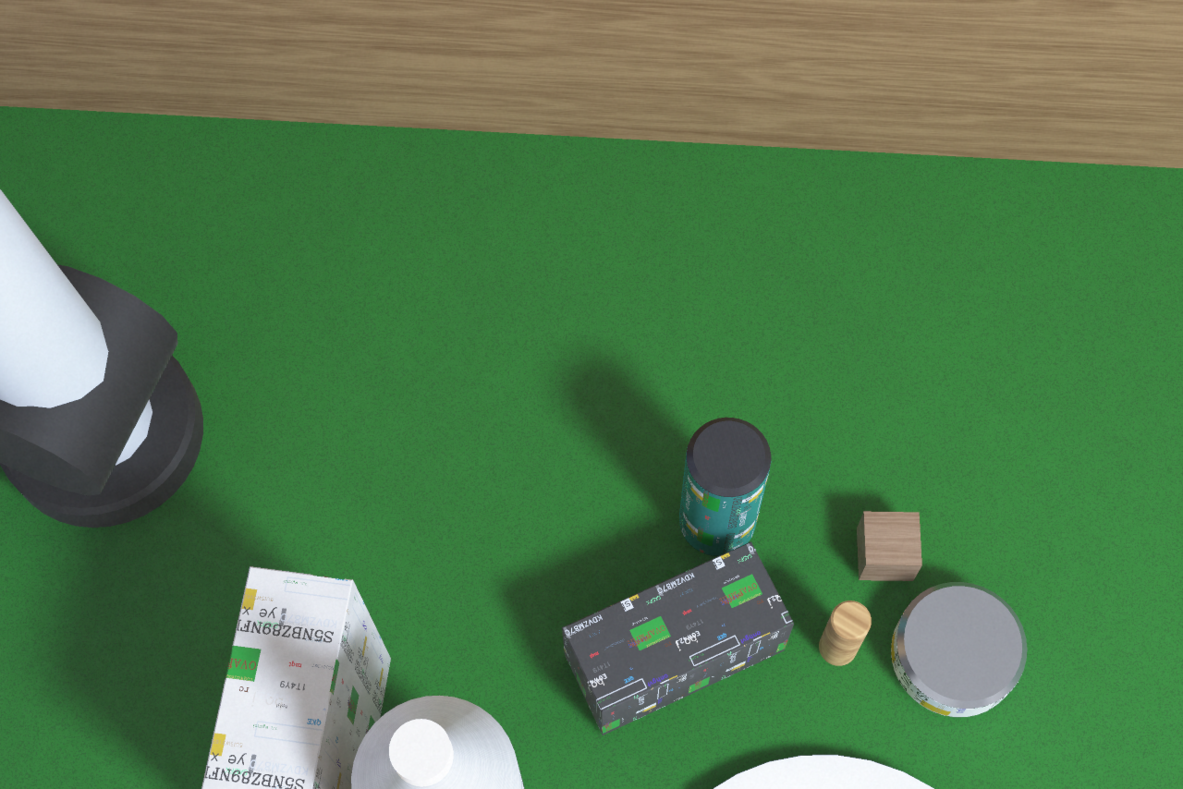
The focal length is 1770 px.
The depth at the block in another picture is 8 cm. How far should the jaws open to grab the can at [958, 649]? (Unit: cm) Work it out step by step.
Distance from the camera ≈ 115.3 cm
Edges: (911, 602), (1005, 696)
Size in pixels = sqrt((1005 - 911)^2 + (696 - 602)^2) = 133 px
True size = distance from the camera * size in pixels / focal length = 115.3 * 133 / 1770 = 8.7 cm
